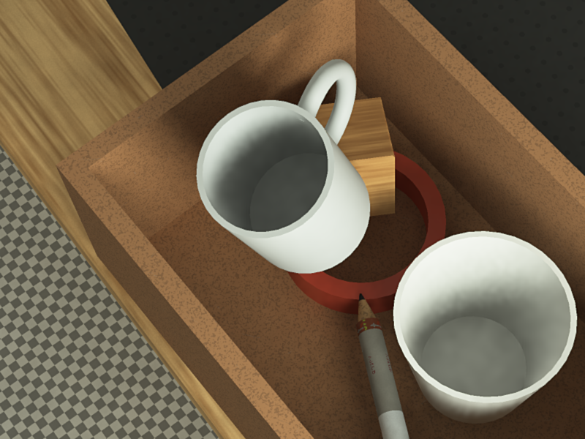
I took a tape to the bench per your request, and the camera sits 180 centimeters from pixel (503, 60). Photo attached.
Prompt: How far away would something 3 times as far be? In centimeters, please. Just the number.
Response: 540

